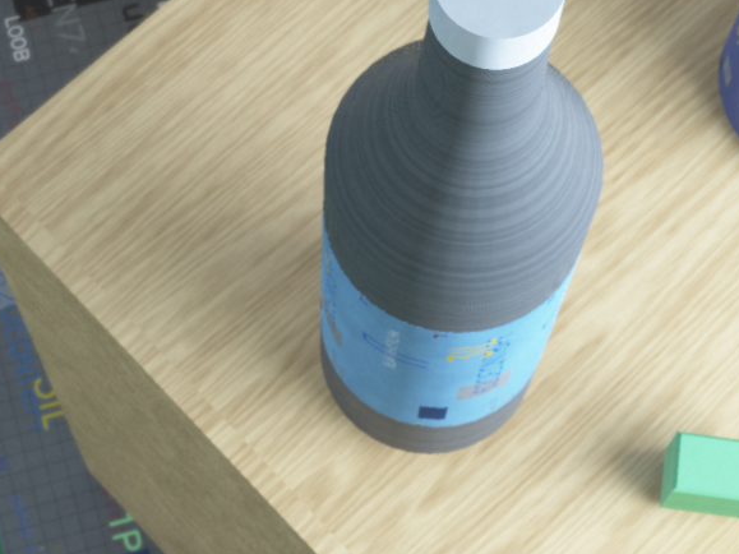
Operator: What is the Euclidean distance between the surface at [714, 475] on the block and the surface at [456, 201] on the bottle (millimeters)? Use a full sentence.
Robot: A string stretched from the surface at [714, 475] on the block to the surface at [456, 201] on the bottle would measure 215 mm.
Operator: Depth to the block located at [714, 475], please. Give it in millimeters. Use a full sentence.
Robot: The camera is separated from the block located at [714, 475] by 722 mm.
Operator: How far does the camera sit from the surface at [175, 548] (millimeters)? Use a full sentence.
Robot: The camera sees the surface at [175, 548] at a depth of 1152 mm.
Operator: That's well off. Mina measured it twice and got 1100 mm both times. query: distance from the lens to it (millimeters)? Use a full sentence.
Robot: The distance from the camera to the surface at [175, 548] is 1100 mm.
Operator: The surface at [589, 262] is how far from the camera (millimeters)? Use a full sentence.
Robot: The distance between the lens and the surface at [589, 262] is 739 mm.
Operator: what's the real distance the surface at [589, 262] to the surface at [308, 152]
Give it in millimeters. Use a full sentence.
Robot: Measured in 3D, the distance from the surface at [589, 262] to the surface at [308, 152] is 104 mm.
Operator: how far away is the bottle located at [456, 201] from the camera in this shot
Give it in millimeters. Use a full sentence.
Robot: The bottle located at [456, 201] has a depth from the camera of 522 mm.
